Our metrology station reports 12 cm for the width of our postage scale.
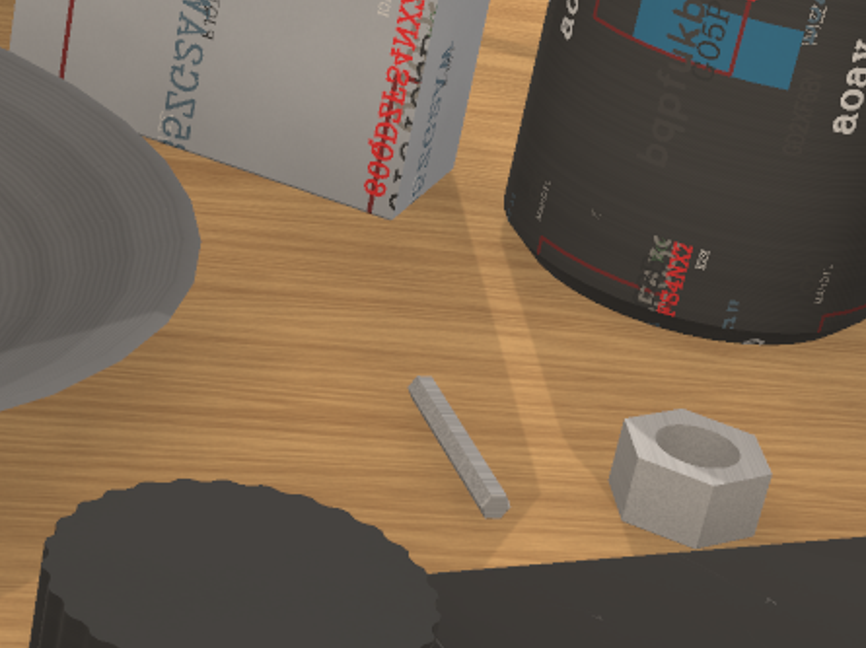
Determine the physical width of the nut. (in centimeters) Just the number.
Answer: 2.8
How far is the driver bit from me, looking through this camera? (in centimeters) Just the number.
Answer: 47.4
